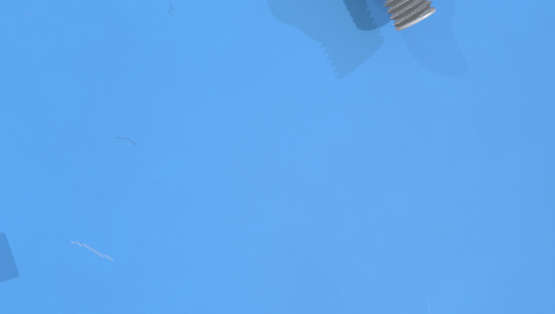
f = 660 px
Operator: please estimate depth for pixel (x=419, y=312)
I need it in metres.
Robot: 0.187
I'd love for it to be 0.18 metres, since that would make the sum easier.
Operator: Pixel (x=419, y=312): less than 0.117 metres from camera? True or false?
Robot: False
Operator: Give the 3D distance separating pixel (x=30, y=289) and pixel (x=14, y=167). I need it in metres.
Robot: 0.027
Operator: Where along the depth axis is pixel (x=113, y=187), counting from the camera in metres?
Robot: 0.154
